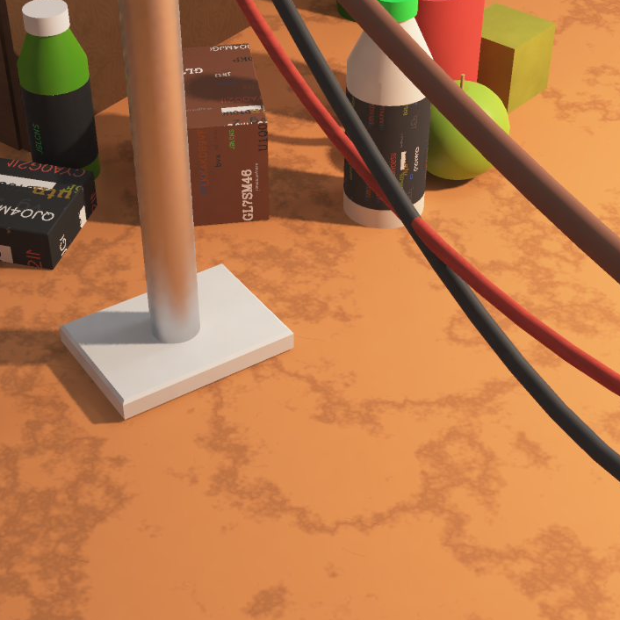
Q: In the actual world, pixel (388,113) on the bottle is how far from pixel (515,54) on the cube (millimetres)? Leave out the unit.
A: 187
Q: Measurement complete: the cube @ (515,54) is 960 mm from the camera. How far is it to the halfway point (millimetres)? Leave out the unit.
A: 480
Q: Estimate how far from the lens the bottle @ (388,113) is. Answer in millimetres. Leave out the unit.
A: 817
